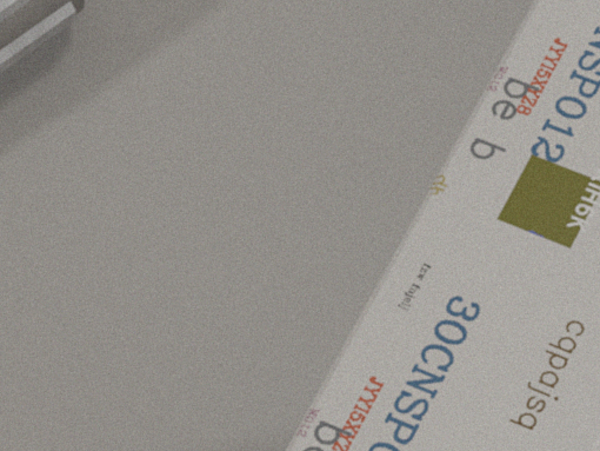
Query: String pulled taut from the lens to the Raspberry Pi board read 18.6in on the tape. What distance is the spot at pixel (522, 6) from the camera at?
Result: The z-distance from the camera to the spot at pixel (522, 6) is 16.5in.
